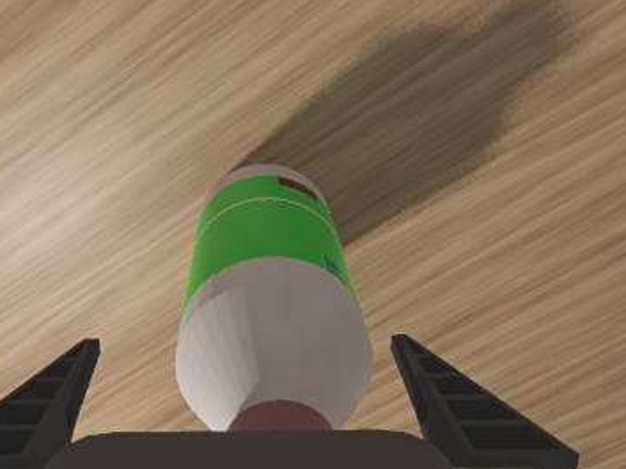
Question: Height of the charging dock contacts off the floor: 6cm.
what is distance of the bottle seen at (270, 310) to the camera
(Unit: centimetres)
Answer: 18.3cm

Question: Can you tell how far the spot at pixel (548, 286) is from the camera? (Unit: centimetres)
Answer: 32.6cm

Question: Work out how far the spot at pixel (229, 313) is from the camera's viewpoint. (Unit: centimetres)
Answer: 18.5cm

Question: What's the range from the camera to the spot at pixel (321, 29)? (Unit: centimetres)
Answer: 26cm

